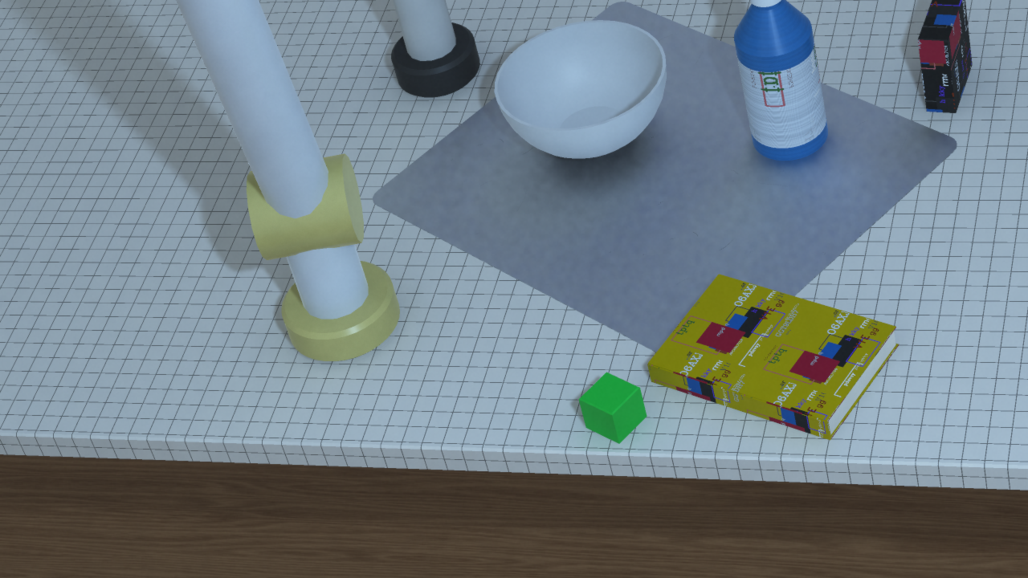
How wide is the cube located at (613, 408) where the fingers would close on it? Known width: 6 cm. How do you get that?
Actual span = 6.0 cm (as stated)
No estimate is needed, so the answer is 6.0 cm.
